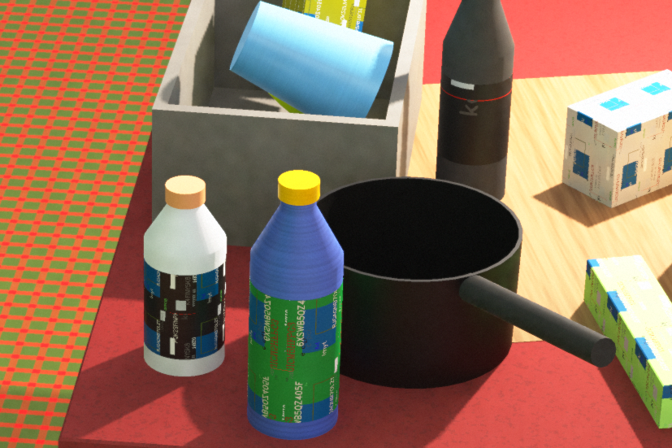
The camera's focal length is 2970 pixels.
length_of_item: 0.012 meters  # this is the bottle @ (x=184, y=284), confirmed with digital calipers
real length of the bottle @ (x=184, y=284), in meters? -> 0.012 meters can't be right. It looks like about 0.16 meters.
